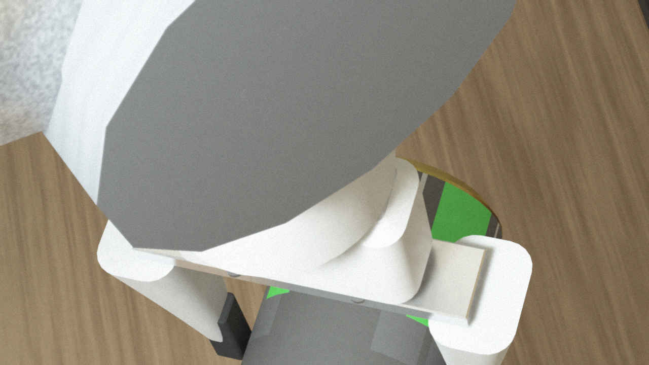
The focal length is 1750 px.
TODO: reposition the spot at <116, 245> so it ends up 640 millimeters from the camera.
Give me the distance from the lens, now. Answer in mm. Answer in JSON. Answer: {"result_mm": 473}
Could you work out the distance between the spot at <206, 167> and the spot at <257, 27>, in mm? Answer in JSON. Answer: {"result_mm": 34}
